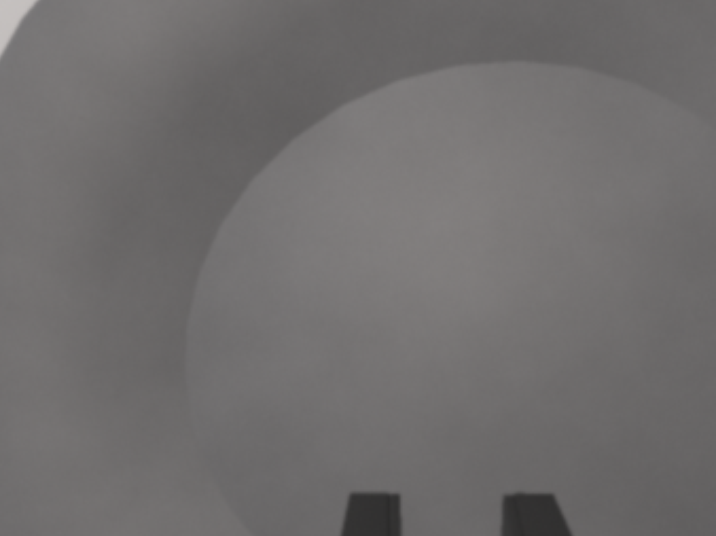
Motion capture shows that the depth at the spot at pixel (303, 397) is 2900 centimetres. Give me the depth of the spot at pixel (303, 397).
2900 centimetres can't be right. It looks like about 22.5 centimetres.
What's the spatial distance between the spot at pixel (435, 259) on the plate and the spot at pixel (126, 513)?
Looks like 9.8 centimetres.
